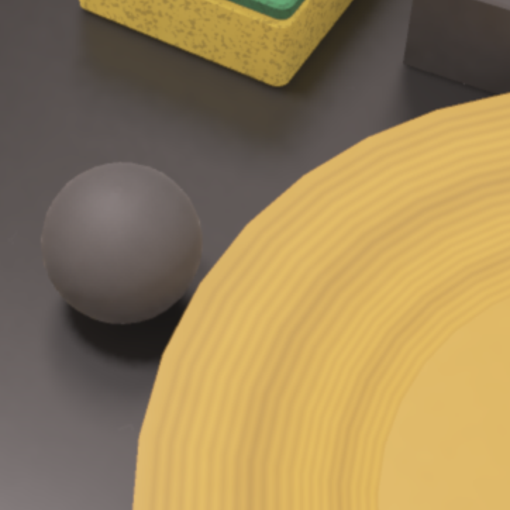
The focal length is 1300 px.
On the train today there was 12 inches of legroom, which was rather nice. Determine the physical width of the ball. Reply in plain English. Roughly 1.5 inches.
